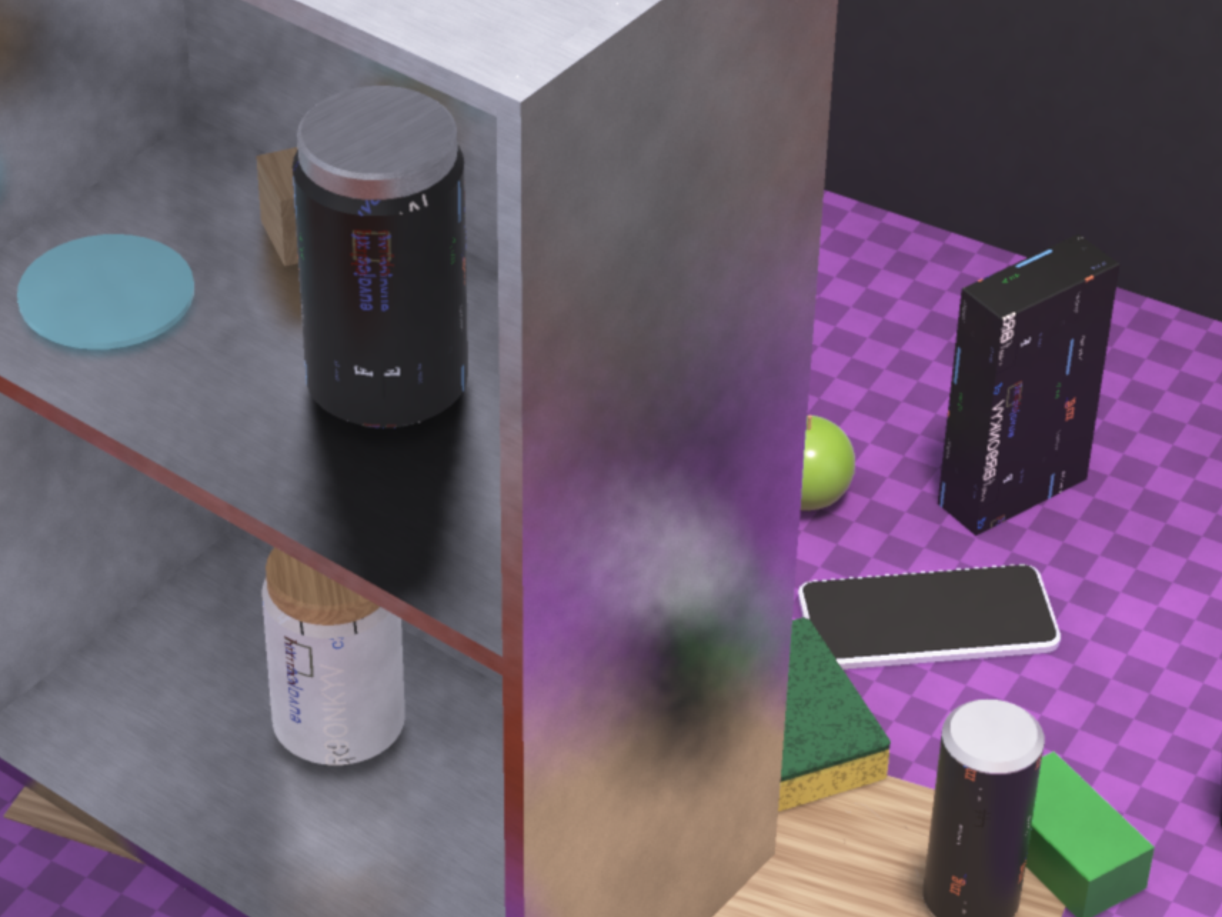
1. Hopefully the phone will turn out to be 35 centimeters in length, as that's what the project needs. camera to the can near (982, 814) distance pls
168 centimeters.
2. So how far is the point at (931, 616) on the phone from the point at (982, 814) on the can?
26 centimeters.
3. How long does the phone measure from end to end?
14 centimeters.
